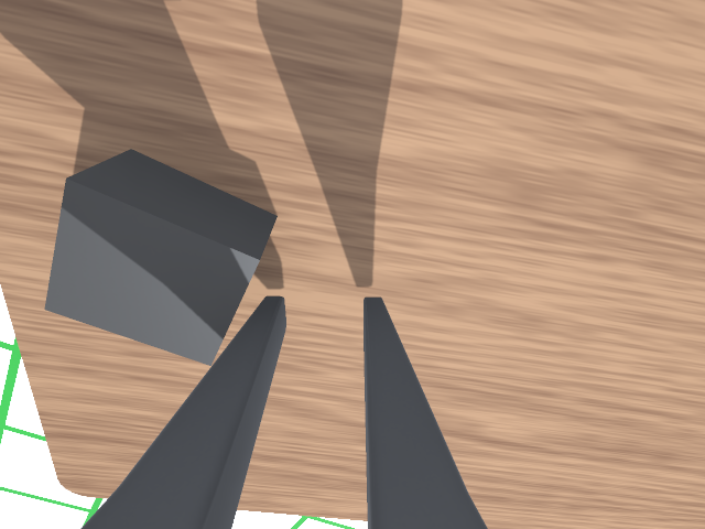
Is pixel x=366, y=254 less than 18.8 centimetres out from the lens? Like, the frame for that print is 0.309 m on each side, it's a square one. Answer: Yes
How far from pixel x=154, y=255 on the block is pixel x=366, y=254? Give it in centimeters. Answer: 6.2 centimetres
